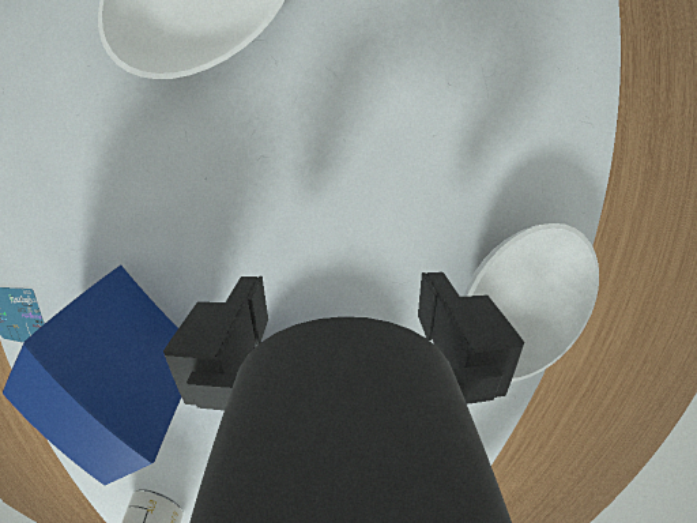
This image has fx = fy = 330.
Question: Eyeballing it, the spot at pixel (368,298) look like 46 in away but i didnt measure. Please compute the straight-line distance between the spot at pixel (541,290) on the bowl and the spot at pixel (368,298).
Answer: Around 4.9 in.

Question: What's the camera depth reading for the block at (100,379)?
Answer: It's roughly 4.5 in from the lens.

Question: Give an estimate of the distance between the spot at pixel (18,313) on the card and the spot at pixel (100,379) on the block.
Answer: Roughly 7 in.

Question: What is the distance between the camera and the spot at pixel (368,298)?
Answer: Maybe 7.7 in.

